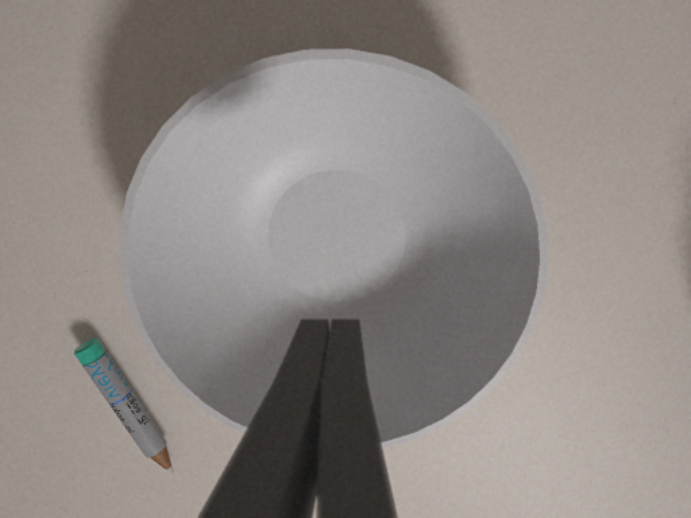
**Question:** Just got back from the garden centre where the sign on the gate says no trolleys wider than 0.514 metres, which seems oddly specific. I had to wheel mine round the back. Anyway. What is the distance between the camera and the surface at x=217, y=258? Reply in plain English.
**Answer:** The surface at x=217, y=258 sits 0.227 metres from the camera.

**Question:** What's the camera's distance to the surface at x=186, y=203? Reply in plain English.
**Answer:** The distance between the lens and the surface at x=186, y=203 is 0.205 metres.

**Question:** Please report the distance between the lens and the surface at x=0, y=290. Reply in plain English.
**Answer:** The camera sees the surface at x=0, y=290 at a depth of 0.25 metres.

